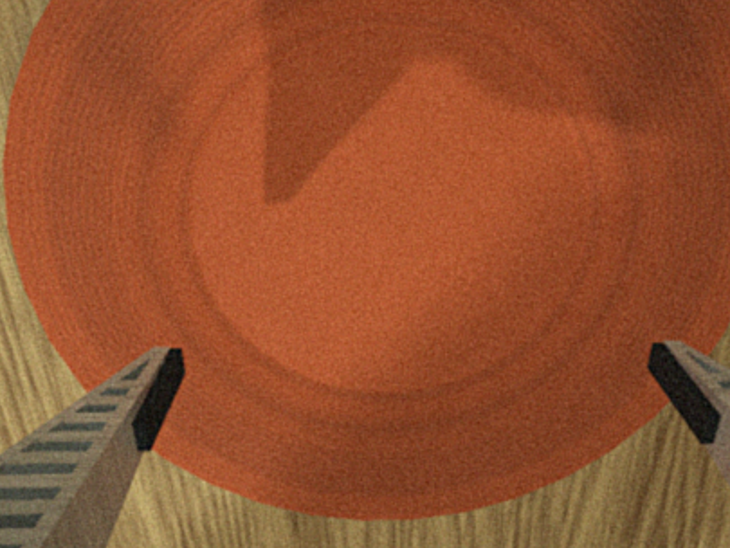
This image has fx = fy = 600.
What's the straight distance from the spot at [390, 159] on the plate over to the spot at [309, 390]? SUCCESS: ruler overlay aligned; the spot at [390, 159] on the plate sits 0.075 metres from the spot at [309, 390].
0.075 metres

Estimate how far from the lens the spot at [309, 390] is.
0.182 metres

